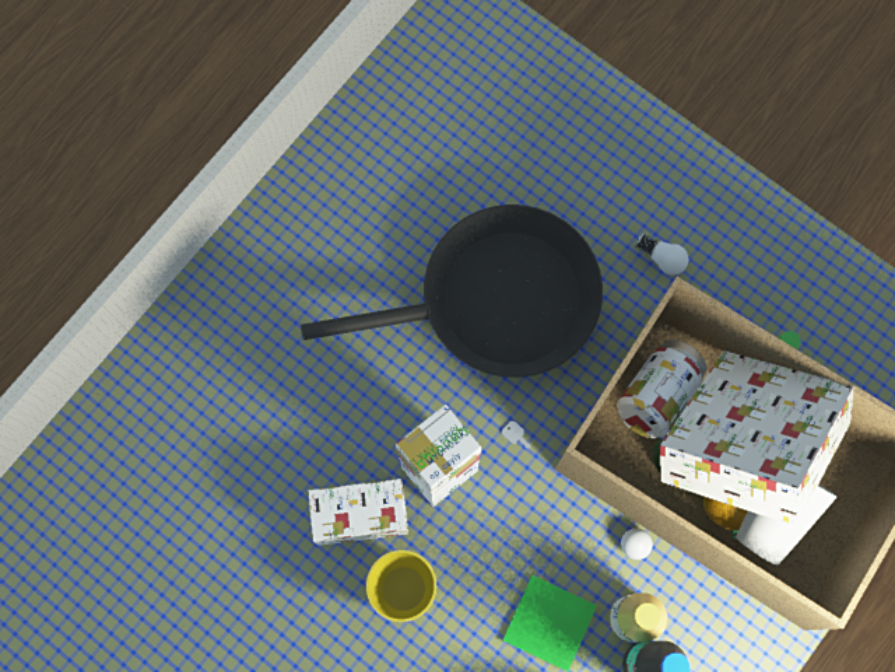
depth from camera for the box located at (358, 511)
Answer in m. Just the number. 1.65
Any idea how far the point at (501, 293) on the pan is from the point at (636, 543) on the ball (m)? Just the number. 0.38
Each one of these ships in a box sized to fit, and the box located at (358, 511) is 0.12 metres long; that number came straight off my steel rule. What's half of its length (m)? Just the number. 0.06
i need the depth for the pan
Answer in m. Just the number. 1.82
